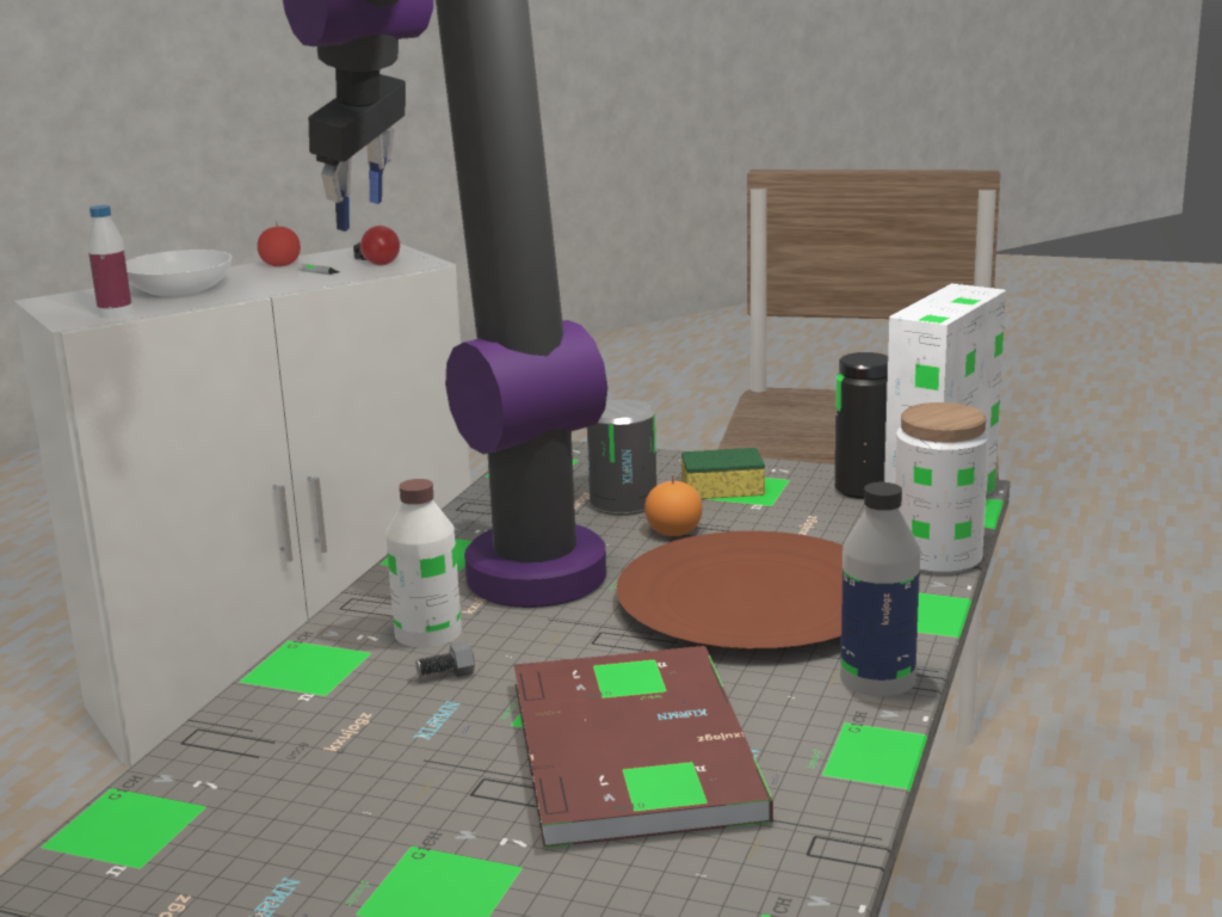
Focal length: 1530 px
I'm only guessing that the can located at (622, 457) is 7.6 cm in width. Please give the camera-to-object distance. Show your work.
Actual size ≈ 7.2 cm
Opposite edges: (588, 457), (655, 457)
Size in pixels = 655 - 588 = 67 px
Depth = focal length × actual size / size in pixels = 1530 × 7.2 / 67 = 164.4 cm
